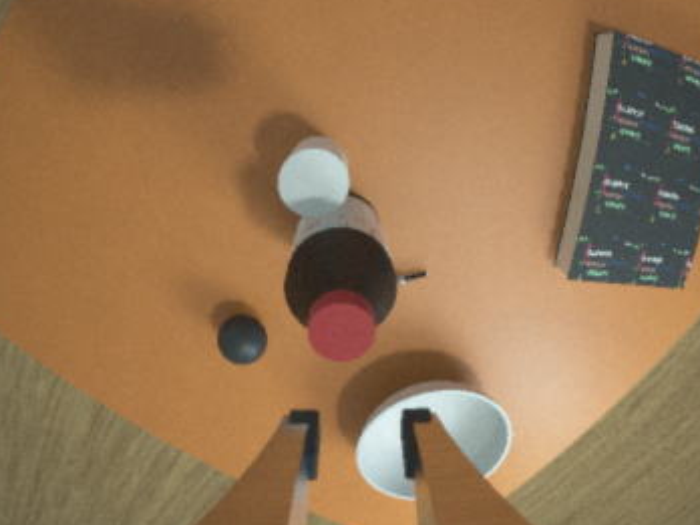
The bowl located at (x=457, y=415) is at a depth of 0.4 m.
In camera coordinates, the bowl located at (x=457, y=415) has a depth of 0.4 m.
